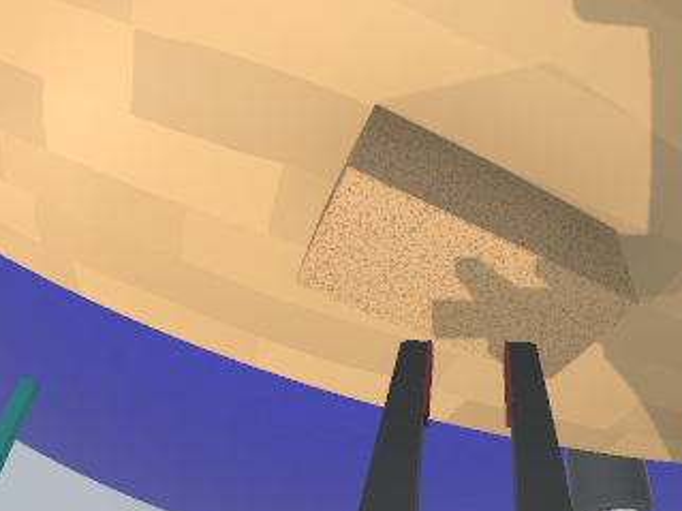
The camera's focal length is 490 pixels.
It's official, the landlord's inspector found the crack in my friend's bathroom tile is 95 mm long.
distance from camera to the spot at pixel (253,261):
260 mm
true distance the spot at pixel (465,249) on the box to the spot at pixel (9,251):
339 mm
